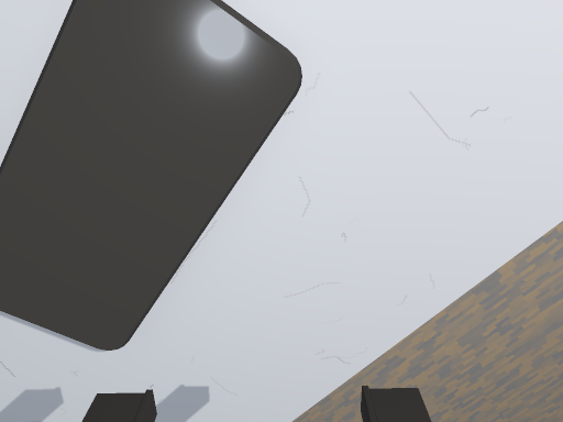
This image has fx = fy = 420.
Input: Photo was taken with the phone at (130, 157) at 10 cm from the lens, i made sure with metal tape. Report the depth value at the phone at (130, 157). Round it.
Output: The depth is 10 cm.
